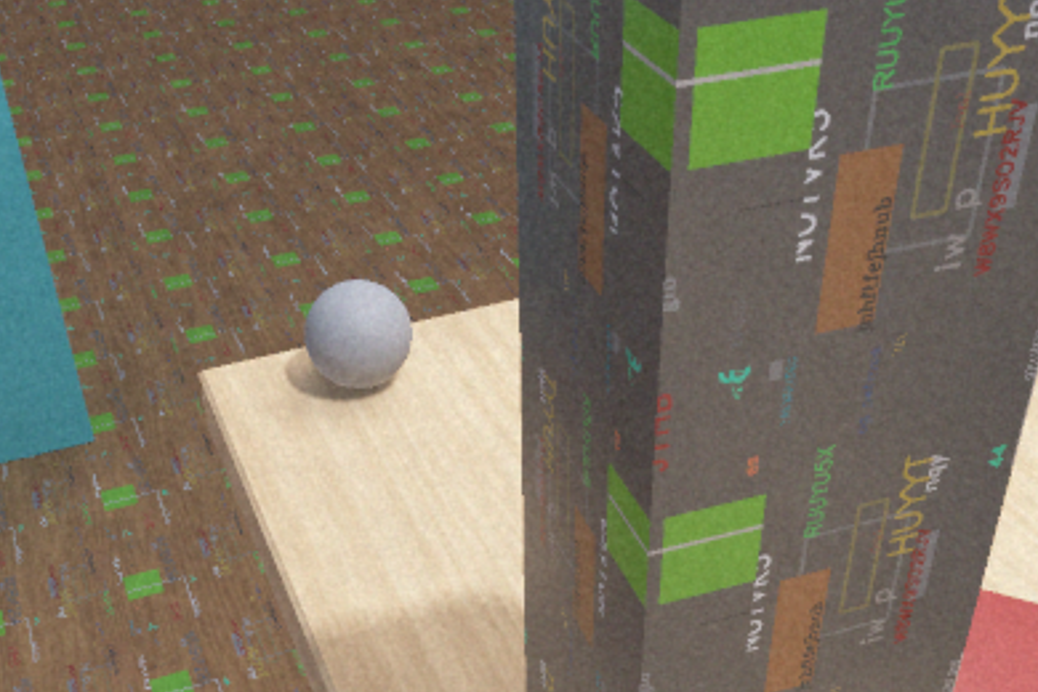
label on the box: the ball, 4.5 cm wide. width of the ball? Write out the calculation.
Physical span = 4.5 cm (from the question)
So the width is 4.5 cm.
